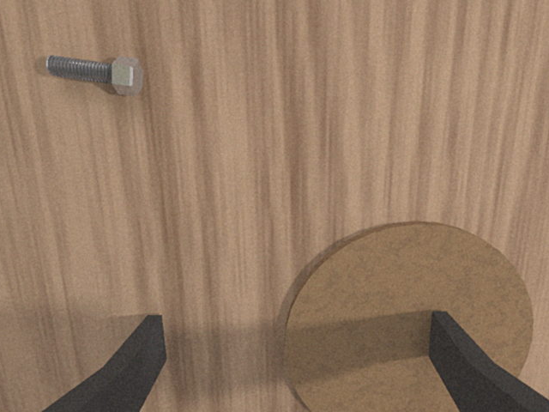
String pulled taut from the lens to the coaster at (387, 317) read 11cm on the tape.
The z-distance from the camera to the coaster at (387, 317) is 11cm.
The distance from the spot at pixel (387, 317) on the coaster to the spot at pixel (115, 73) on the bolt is 10cm.
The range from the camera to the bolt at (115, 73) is 8.9cm.
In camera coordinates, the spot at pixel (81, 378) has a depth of 12cm.
